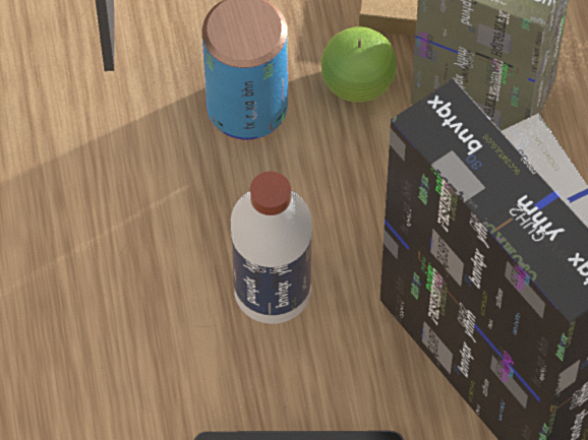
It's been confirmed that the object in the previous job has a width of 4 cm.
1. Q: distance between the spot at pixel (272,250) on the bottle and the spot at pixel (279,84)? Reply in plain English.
I'd say 18 cm.
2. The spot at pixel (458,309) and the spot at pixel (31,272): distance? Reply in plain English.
Straight line: 36 cm.
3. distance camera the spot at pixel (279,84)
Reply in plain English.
That's 206 cm.
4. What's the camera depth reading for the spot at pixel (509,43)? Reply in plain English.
199 cm.
